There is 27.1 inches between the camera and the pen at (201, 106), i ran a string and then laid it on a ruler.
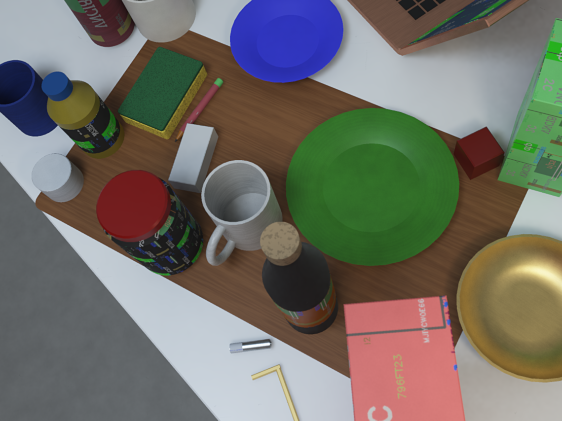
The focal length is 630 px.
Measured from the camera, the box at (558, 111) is 18.8 inches away.
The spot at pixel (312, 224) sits 24.3 inches from the camera.
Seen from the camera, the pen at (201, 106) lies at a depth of 27.1 inches.
